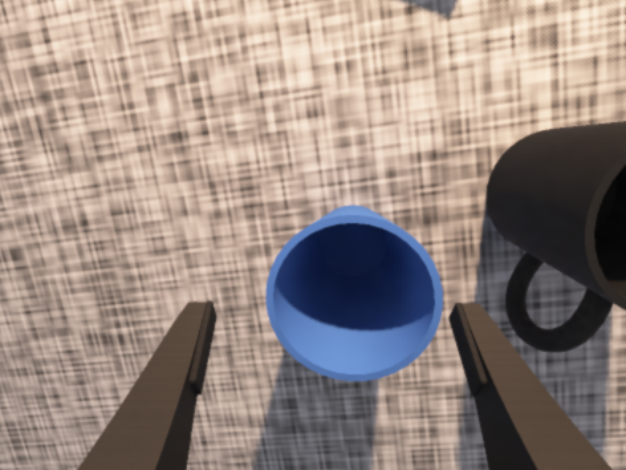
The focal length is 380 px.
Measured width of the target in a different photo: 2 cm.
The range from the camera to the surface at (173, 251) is 25 cm.
